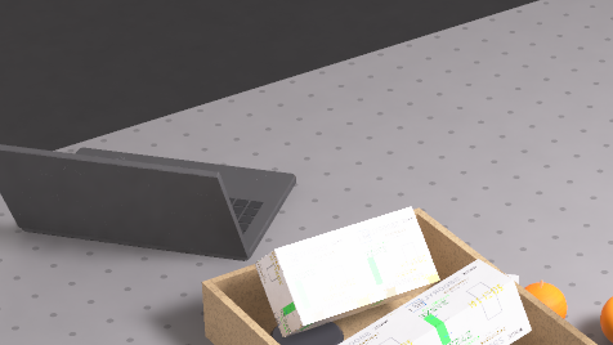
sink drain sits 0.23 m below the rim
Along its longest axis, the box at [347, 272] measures 0.2 m.
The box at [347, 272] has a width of 0.1 m.
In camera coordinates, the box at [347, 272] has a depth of 2.5 m.
